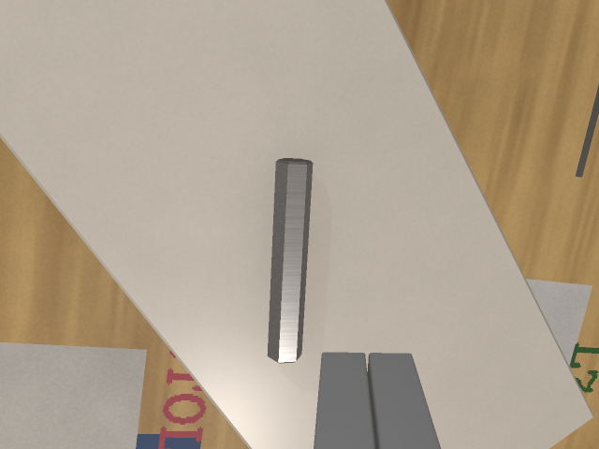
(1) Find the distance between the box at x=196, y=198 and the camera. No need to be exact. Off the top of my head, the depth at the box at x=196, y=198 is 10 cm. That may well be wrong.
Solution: Estimated at 13 cm.
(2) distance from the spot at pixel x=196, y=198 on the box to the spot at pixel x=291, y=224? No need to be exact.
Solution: About 2 cm.
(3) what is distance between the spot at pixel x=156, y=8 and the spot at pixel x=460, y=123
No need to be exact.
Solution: Close to 9 cm.
